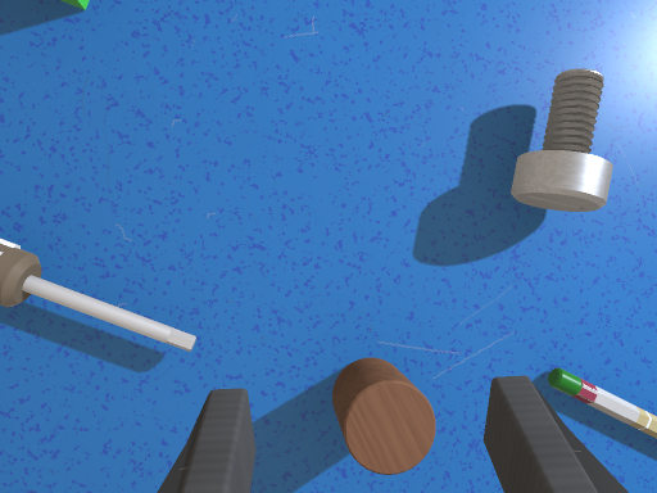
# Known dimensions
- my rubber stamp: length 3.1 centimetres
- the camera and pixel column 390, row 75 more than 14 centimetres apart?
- Yes
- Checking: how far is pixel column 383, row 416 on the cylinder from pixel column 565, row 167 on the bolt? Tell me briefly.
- Just about 12 centimetres.
